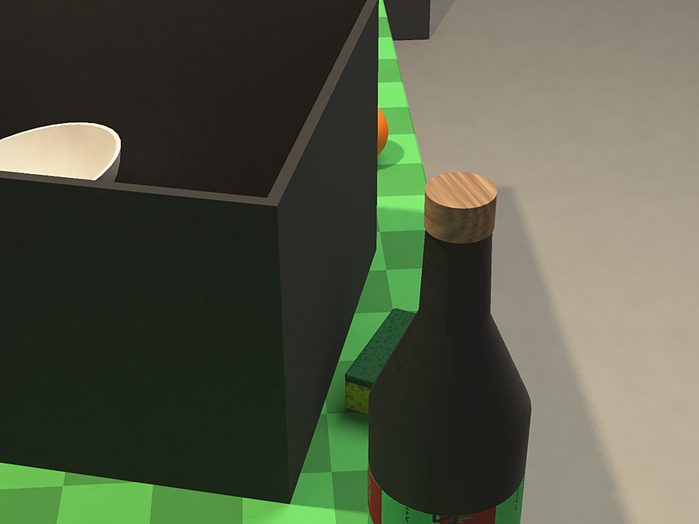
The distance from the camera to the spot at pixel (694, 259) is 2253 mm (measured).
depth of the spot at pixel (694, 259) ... 2253 mm
